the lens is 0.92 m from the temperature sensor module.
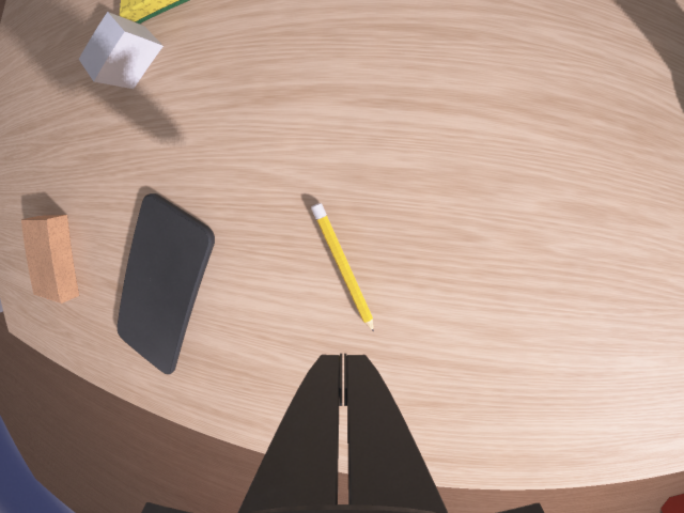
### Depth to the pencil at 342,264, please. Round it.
about 0.22 m

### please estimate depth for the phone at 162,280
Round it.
about 0.26 m

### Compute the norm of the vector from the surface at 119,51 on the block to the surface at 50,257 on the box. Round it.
about 0.22 m

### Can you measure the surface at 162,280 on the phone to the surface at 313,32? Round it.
about 0.22 m

